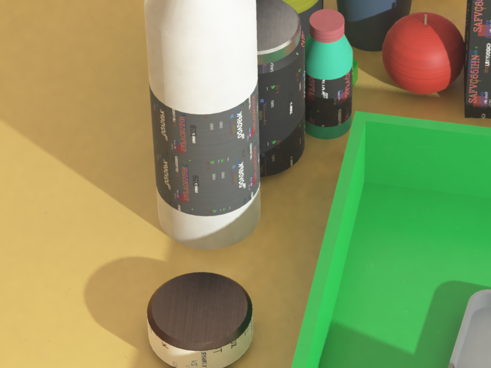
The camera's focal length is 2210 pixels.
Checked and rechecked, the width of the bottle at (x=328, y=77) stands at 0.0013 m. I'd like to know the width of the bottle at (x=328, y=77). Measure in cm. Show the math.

0.0013 m can't be right, so I'll go by the picture.
Distance ~ 191.8 cm
Opposite edges: (305, 74), (352, 74)
Apparent size = 352 - 305 = 47 px
Real size = distance * apparent size / focal length = 191.8 * 47 / 2210 = 4.1 cm
